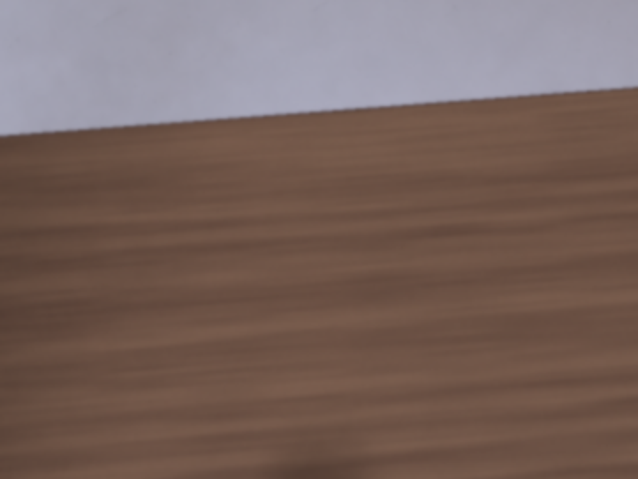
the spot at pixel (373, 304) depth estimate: 25 centimeters
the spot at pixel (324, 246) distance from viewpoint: 26 centimeters
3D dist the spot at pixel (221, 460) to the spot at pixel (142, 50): 103 centimeters
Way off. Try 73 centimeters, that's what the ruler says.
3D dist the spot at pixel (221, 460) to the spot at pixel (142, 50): 73 centimeters
